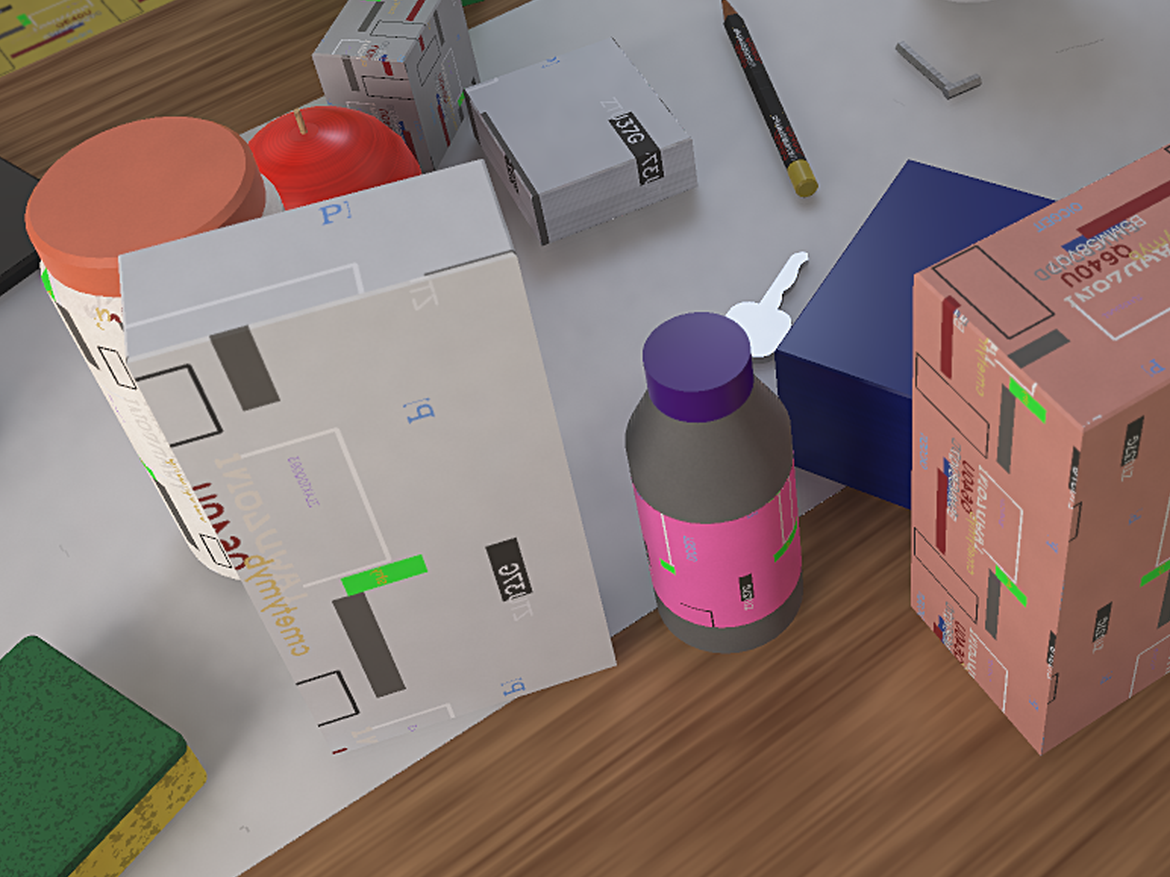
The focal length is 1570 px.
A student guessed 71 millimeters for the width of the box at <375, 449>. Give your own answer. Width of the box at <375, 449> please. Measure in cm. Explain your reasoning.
Distance ~ 40.2 cm
Endpoints: (204, 511), (554, 418)
Size in the image = sqrt((554 - 204)**2 + (511 - 418)**2) = 362 px
Actual size = distance * size in the image / focal length = 40.2 * 362 / 1570 = 9.3 cm
